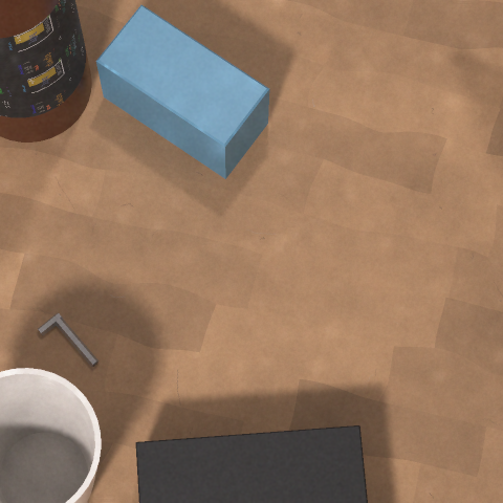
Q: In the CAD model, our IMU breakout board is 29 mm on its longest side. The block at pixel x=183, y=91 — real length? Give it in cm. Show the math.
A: Depth ≈ 96.2 cm
Endpoints: (111, 42), (254, 138)
Size in pixels = √((254 - 111)² + (138 - 42)²) = 172 px
Focal length ≈ 1640 px
True size = depth · size in pixels / focal length = 96.2 · 172 / 1640 = 10.1 cm
